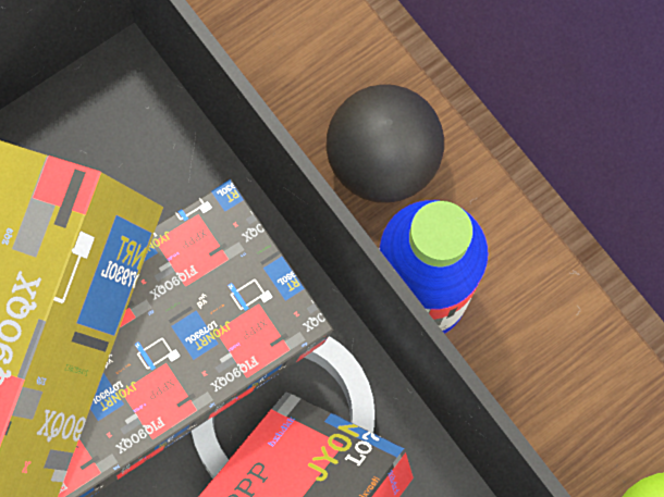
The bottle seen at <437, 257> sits 705 mm from the camera.
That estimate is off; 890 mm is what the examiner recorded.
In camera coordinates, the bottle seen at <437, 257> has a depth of 890 mm.
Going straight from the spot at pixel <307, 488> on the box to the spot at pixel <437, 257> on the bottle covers 168 mm.
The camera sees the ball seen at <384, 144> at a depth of 988 mm.
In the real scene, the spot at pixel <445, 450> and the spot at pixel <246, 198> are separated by 232 mm, point to point.
